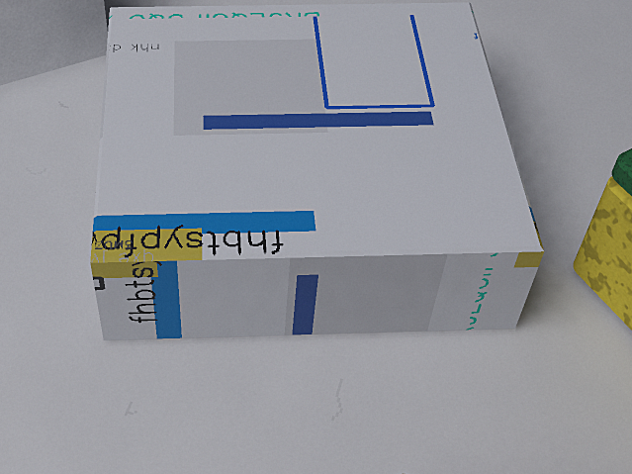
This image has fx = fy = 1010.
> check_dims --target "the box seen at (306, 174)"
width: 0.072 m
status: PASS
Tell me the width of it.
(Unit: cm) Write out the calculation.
Actual size: about 7.2 cm (given)
There's nothing to calculate: the width is 7.2 cm.
